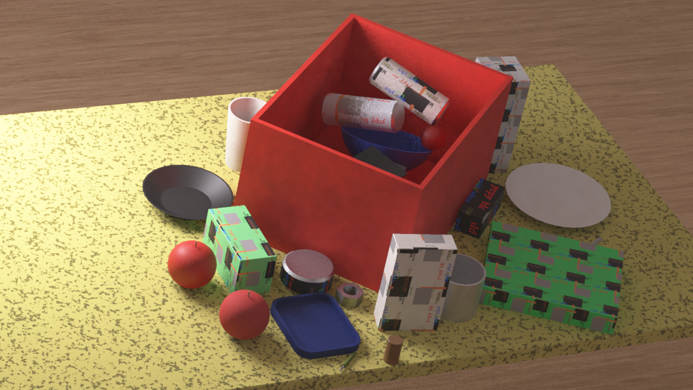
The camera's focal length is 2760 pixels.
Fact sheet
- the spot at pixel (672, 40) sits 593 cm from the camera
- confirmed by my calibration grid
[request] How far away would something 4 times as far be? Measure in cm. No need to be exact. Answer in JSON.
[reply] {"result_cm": 2372}
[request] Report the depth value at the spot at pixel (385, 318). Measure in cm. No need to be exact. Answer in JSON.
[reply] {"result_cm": 390}
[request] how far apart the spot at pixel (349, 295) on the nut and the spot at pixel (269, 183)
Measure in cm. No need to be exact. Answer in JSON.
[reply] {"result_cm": 20}
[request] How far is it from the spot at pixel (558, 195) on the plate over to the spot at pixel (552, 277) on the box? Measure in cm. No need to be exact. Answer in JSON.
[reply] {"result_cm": 26}
